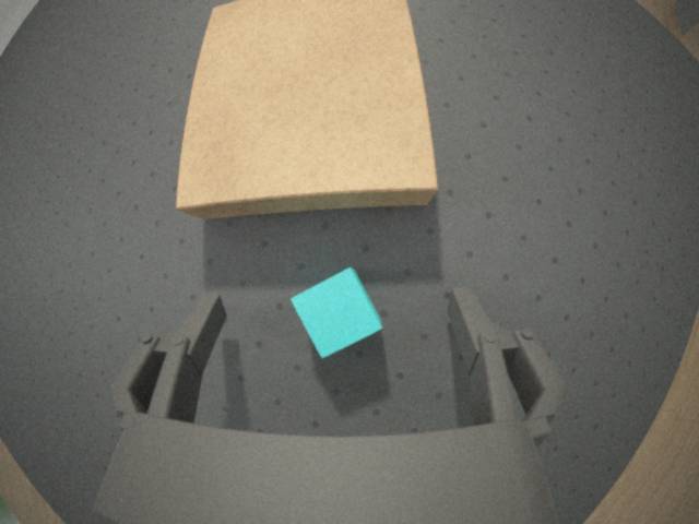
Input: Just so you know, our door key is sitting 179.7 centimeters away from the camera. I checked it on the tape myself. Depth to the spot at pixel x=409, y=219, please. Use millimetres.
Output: 136mm.
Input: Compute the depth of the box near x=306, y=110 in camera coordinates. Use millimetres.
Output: 116mm.
